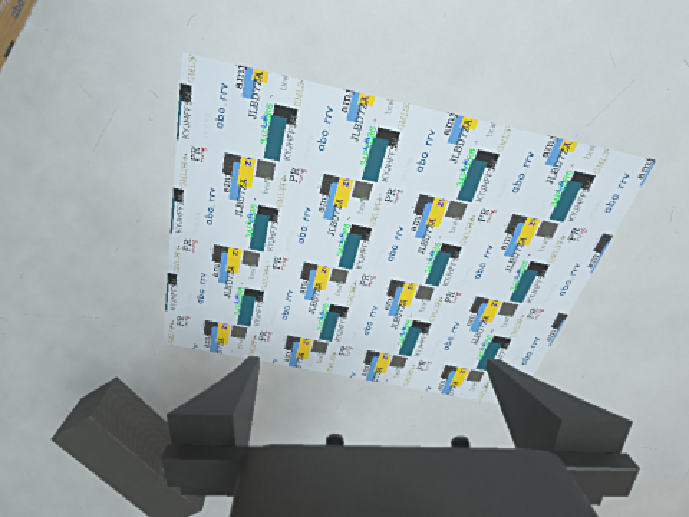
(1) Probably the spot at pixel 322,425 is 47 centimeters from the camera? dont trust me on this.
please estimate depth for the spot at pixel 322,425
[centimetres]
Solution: Around 34.8 cm
